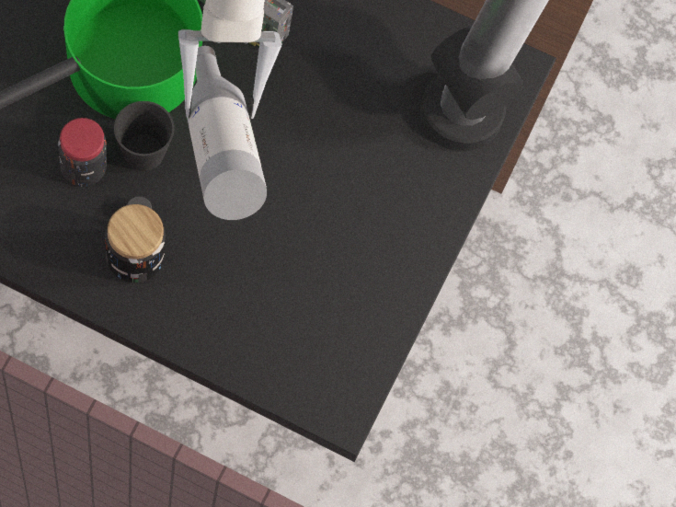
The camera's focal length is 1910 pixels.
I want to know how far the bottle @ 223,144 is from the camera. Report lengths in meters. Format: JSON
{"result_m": 2.3}
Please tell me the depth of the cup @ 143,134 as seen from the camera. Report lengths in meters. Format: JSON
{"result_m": 2.79}
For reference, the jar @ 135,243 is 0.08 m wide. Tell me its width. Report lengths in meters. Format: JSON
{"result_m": 0.08}
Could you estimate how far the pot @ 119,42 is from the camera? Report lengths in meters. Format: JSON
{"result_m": 2.87}
